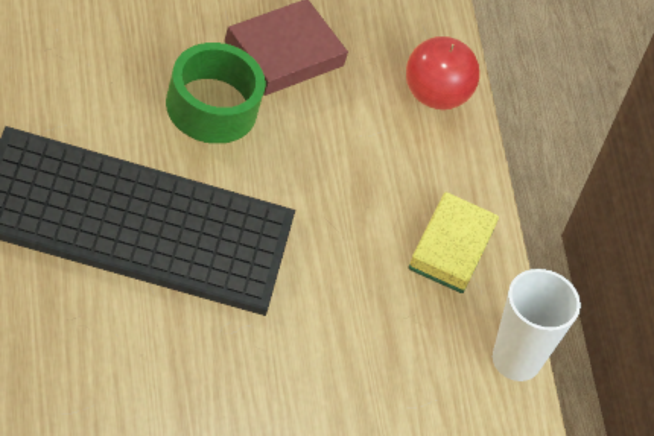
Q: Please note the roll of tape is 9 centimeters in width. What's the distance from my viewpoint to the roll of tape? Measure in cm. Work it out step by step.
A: Actual size = 9.0 cm (as stated)
Edges: (171, 81), (259, 105)
Size in the image = √((259 - 171)² + (105 - 81)²) = 91 px
Focal length ≈ 2530 px
Distance = focal length · actual size / size in the image = 2530 · 9.0 / 91 = 250.2 cm
